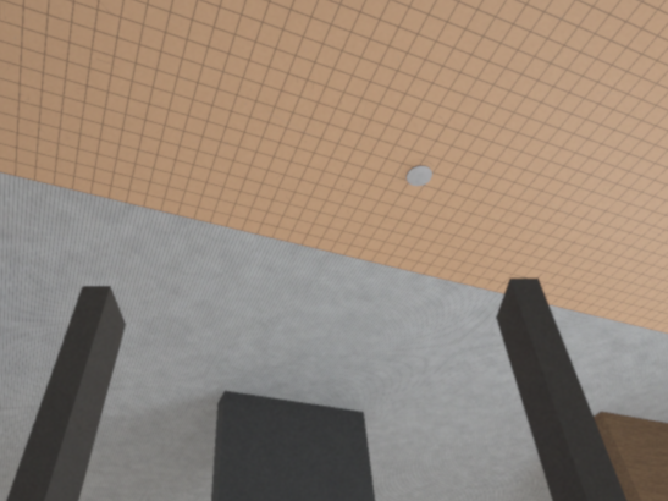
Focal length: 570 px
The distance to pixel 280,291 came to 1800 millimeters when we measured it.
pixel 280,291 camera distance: 1800 millimeters
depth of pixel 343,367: 2152 millimeters
